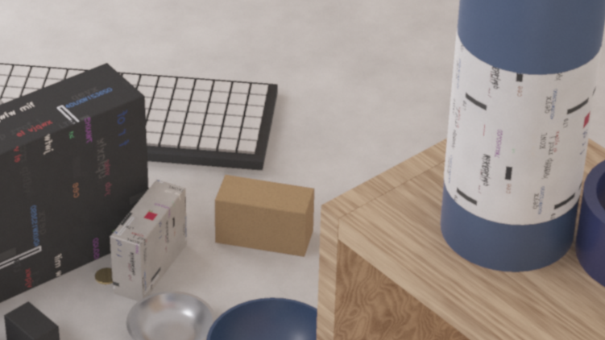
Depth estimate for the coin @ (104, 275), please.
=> Roughly 1656 mm
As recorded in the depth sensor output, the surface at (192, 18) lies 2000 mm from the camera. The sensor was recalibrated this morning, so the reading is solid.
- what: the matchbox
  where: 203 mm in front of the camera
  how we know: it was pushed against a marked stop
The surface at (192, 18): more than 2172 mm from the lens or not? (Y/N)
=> N
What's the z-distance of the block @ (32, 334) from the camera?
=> Roughly 1556 mm
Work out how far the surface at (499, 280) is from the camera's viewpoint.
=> Roughly 1177 mm
